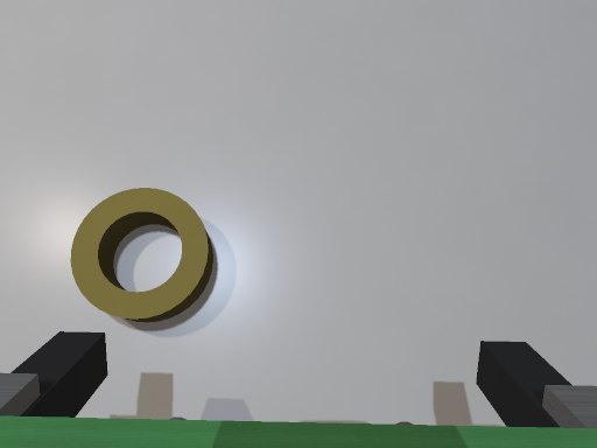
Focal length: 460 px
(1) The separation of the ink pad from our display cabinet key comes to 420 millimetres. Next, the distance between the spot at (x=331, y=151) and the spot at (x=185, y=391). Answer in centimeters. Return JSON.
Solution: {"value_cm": 12.3}
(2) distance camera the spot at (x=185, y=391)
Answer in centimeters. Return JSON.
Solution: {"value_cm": 18.3}
